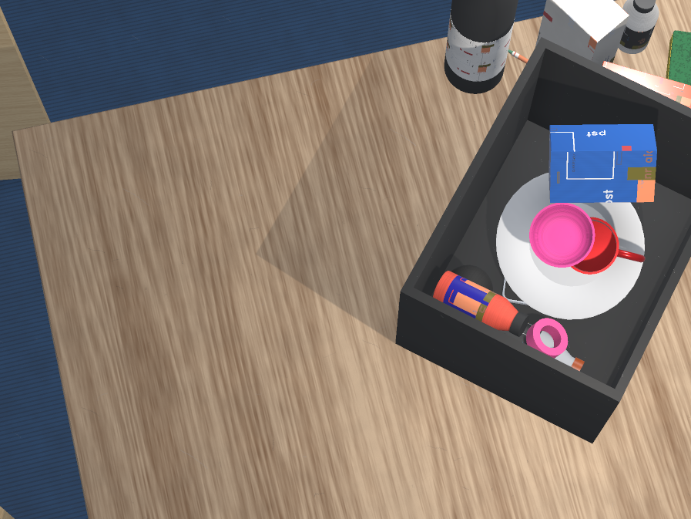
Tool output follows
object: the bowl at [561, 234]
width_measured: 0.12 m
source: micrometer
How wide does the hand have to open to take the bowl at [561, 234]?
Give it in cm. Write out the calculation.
Real size = 12.0 cm (your figure)
So the width is 12.0 cm.
